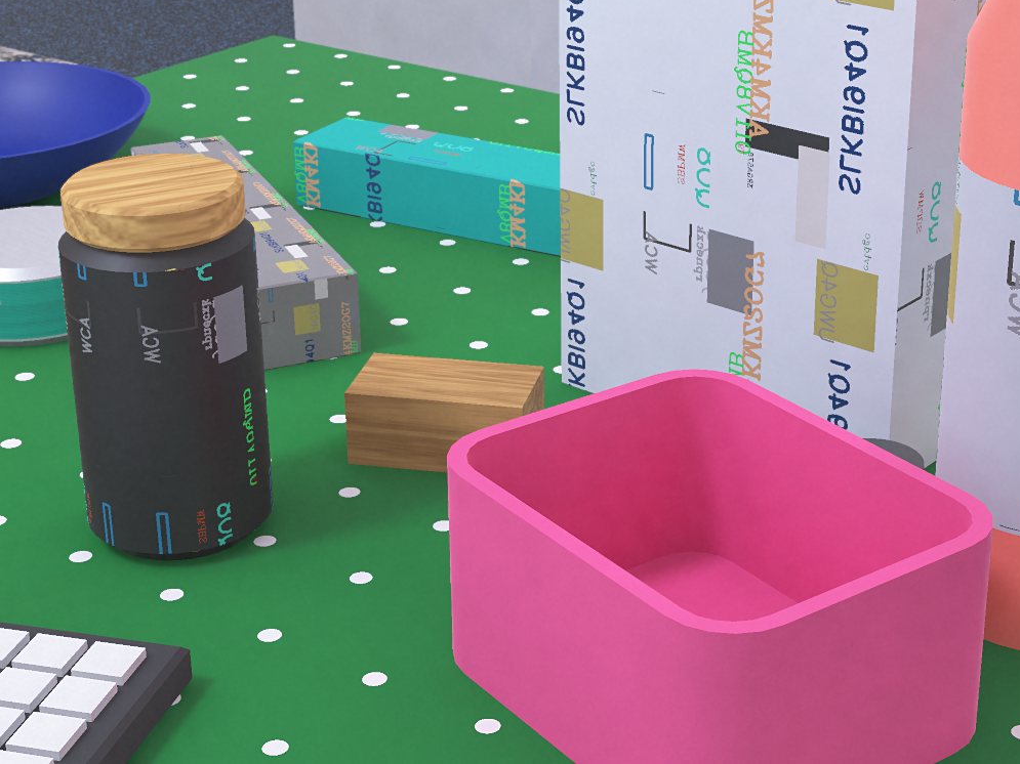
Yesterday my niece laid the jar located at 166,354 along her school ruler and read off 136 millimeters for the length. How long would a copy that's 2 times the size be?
Going by the figure you gave, it's 272 millimeters.

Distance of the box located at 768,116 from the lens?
The camera is 710 millimeters from the box located at 768,116.

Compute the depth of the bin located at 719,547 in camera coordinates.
The depth is 680 millimeters.

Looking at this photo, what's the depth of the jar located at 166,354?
It's 648 millimeters away.

